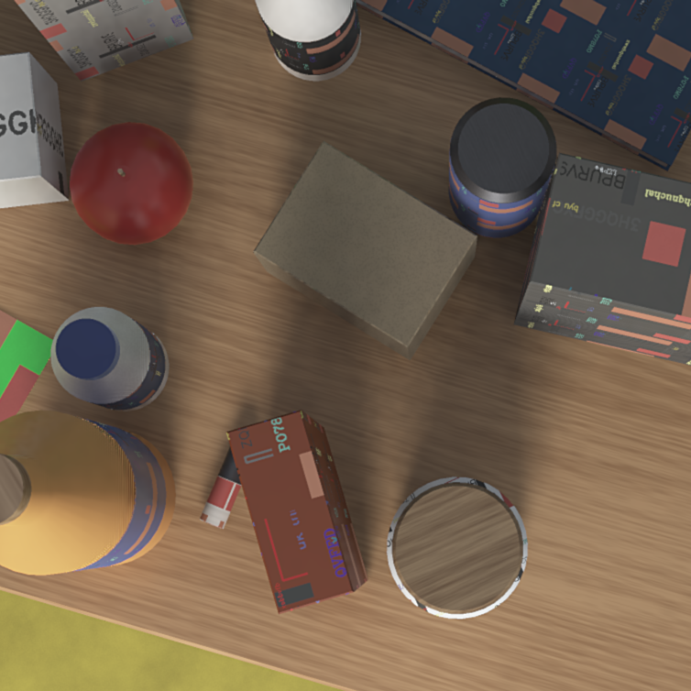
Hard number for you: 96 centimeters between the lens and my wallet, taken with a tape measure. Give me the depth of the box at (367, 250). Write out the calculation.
Physical size ≈ 9.8 cm
Edge pixels: (286, 200), (447, 300)
Apparent size = √((447 - 286)² + (300 - 200)²) = 190 px
Focal length ≈ 2050 px
Distance = focal length × physical size / apparent size = 2050 × 9.8 / 190 = 105.7 cm
